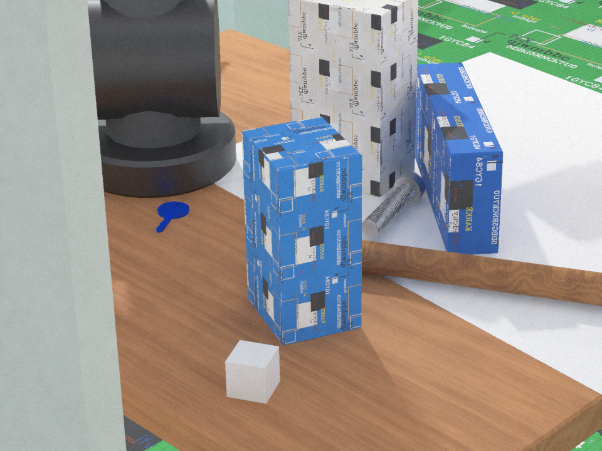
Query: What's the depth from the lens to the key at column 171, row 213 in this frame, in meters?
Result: 1.274 metres.
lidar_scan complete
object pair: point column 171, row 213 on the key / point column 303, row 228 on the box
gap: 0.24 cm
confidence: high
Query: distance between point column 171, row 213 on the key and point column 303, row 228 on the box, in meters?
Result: I think there's been a mix-up: it looks like 0.245 metres, not 0.24 cm.
